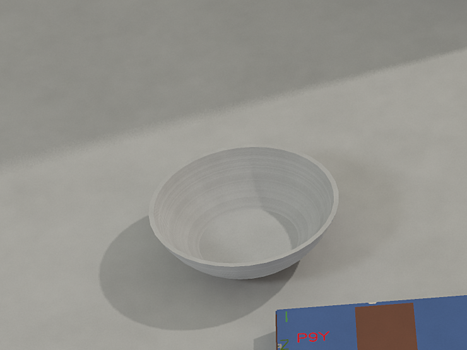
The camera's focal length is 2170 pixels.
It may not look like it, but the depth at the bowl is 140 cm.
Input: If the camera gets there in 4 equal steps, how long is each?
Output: 35 cm.
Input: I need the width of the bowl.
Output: About 12 cm.
